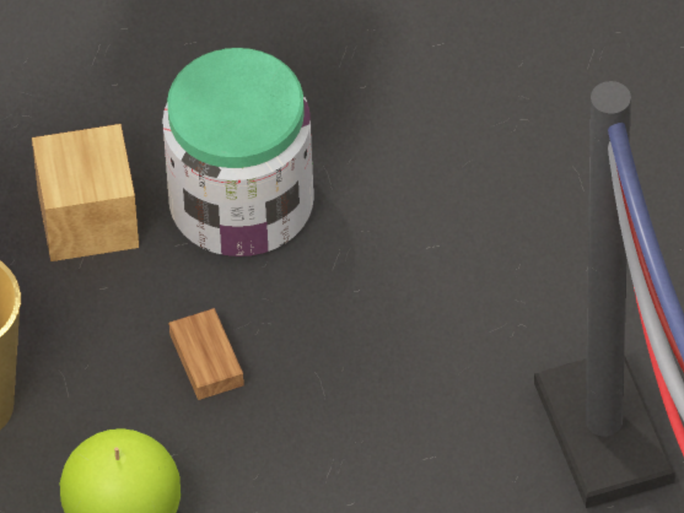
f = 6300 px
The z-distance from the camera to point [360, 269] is 3.8 meters.
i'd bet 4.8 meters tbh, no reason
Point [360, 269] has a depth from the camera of 3.8 meters.
